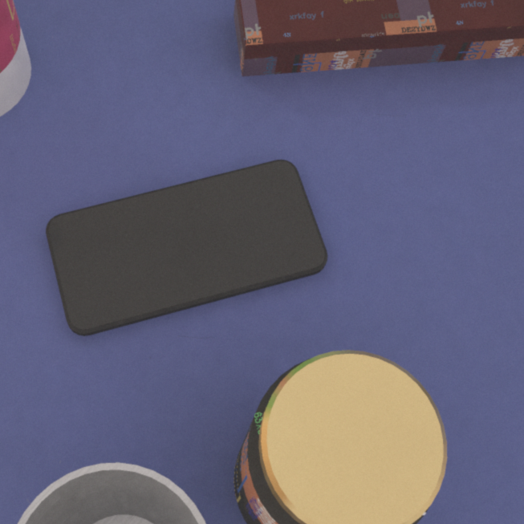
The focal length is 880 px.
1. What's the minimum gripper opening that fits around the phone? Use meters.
Something like 0.074 meters.
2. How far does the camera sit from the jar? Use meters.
0.33 meters from the camera.
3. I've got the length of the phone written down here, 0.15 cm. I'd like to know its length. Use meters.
0.15 cm can't be right. It looks like about 0.153 meters.
